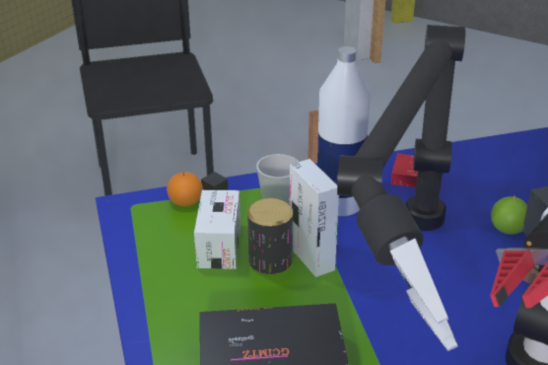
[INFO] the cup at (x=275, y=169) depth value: 1.51 m
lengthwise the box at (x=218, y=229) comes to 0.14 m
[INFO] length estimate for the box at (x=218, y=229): 0.14 m
